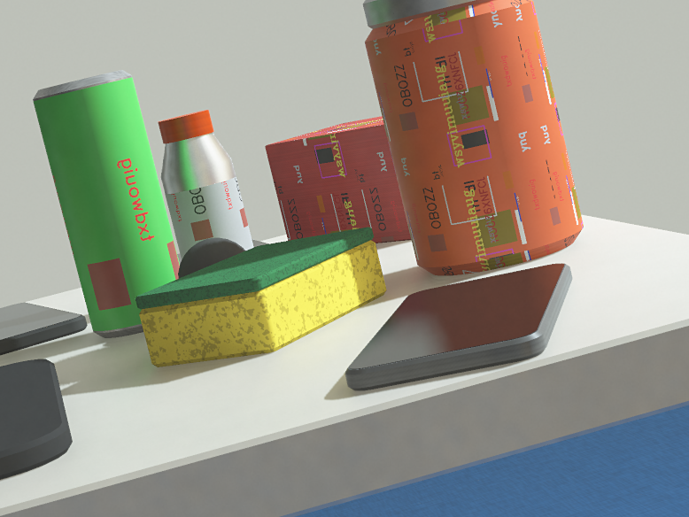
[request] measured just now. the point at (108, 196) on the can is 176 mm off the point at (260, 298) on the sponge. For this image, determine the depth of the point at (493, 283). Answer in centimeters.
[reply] 73.9 cm
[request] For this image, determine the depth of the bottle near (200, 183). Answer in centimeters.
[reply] 98.6 cm
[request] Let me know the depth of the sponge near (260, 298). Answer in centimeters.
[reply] 74.6 cm
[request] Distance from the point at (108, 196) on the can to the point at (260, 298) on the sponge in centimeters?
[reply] 17.6 cm
